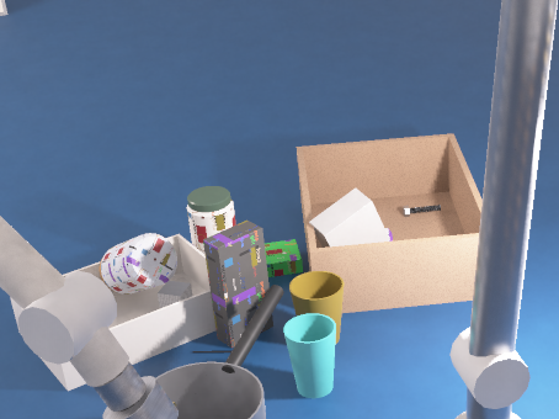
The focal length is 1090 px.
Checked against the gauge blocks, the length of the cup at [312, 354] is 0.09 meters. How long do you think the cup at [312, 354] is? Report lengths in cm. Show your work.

Real span = 9.0 cm (your figure)
There's nothing to calculate: the length is 9.0 cm.
